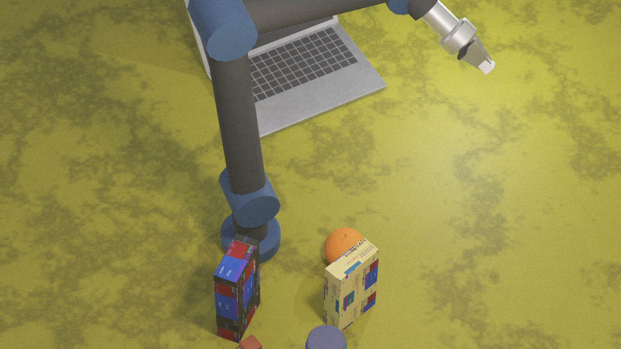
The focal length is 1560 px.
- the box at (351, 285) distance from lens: 2.69 meters.
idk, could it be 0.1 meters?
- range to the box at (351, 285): 2.69 meters.
